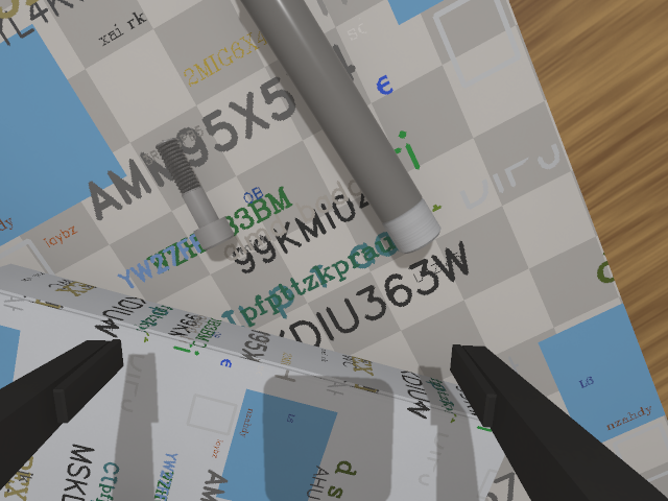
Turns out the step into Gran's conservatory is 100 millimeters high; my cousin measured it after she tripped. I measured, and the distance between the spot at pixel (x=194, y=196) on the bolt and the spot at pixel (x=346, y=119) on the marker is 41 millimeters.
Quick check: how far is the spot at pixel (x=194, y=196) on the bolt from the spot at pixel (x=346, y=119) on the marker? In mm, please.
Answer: 41 mm.
